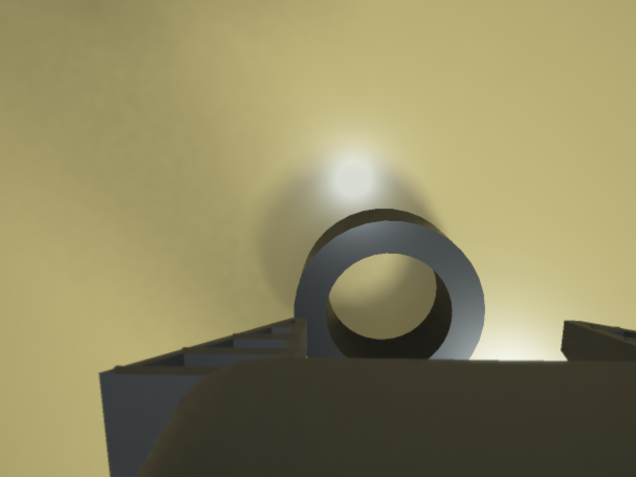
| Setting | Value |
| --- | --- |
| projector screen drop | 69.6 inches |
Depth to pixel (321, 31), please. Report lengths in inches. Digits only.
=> 11.4
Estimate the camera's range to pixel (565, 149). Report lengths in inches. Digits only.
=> 11.7
